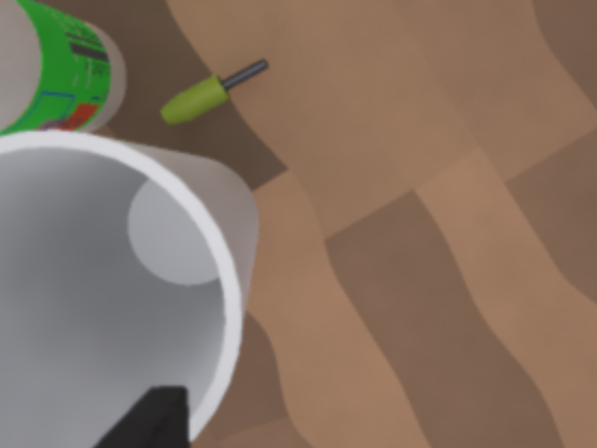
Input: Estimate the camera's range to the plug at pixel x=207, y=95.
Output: 21 cm
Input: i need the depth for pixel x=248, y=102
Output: 22 cm
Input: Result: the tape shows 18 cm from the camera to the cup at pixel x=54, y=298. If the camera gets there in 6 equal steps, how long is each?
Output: 3 cm
